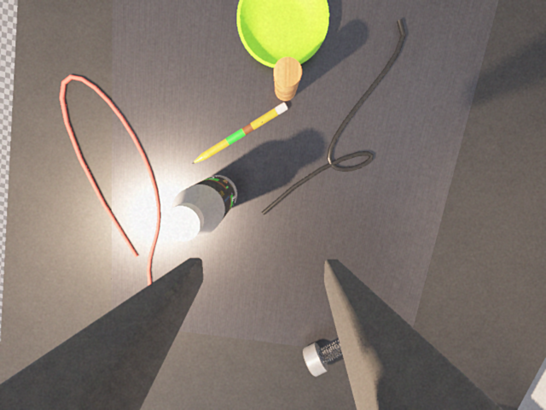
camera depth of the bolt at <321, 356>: 15.3 inches.
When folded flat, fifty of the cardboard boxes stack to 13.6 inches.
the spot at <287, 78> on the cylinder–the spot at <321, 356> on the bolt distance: 13.9 inches.
